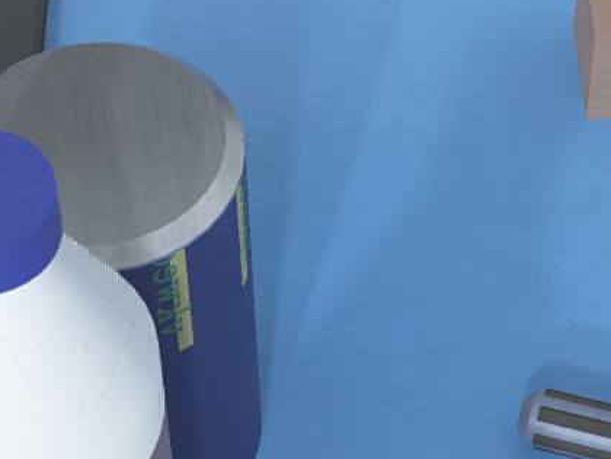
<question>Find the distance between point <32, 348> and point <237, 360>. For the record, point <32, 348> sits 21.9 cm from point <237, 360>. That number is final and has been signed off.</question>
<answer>That's given as 21.9 cm.</answer>
